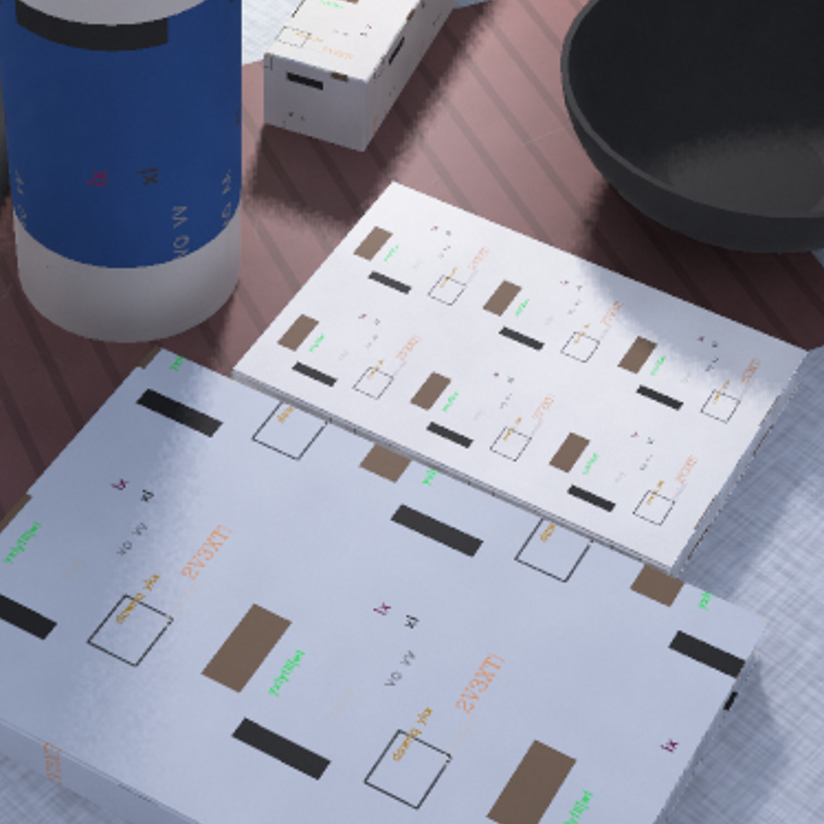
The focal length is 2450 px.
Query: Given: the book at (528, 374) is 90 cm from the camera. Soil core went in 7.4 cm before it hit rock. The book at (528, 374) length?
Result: 17.9 cm.
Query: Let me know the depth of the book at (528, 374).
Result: 90 cm, going by the figure you gave.
